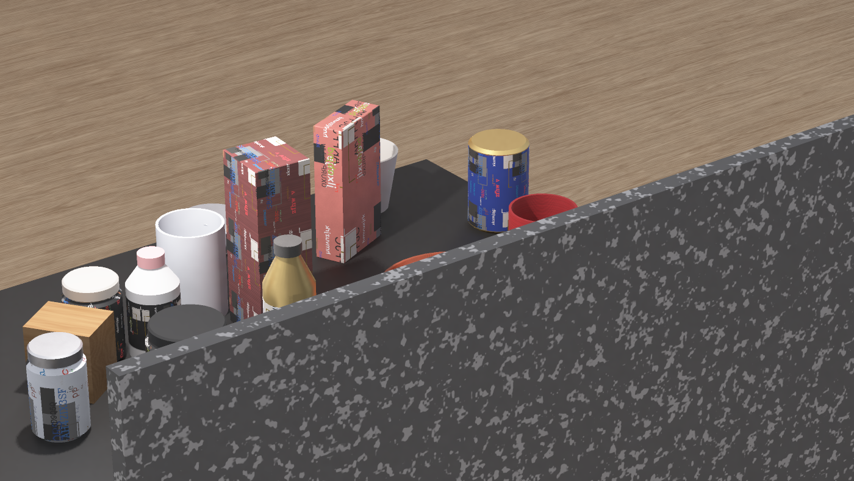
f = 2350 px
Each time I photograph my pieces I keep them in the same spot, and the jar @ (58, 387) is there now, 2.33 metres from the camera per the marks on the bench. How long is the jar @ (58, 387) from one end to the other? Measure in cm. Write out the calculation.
Depth ≈ 233.0 cm, as given
Edges: (53, 332), (62, 442)
Apparent size = sqrt((62 - 53)^2 + (442 - 332)^2) = 110 px
Actual size = depth * apparent size / focal length = 233.0 * 110 / 2350 = 10.9 cm
